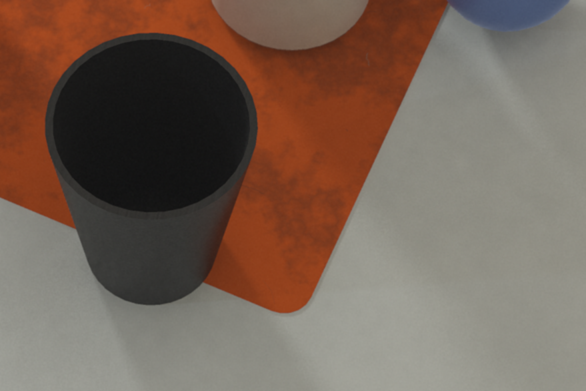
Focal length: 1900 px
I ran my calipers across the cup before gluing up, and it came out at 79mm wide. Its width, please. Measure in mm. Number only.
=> 79
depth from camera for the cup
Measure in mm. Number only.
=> 823
